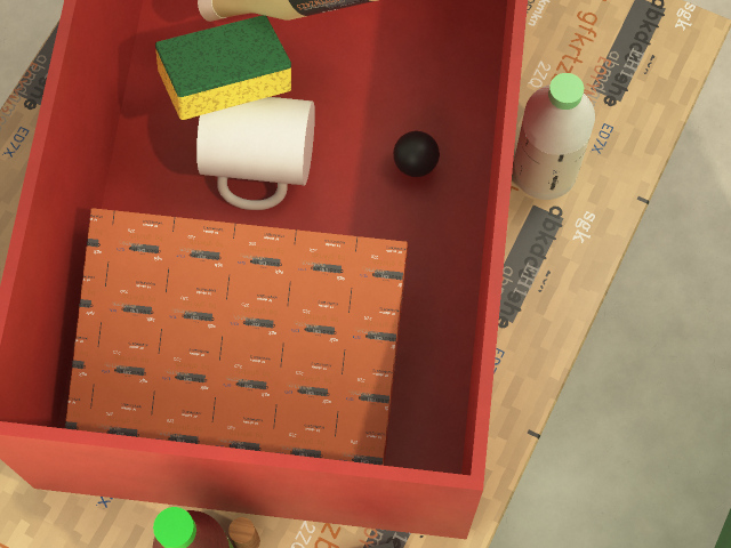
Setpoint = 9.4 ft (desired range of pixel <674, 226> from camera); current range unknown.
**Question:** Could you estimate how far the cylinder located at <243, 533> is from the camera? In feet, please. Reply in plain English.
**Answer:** Around 4 ft.

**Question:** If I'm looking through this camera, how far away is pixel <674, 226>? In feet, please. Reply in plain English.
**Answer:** That's 7.2 ft.

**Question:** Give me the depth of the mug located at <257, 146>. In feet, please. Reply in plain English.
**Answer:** I'd say 4.3 ft.

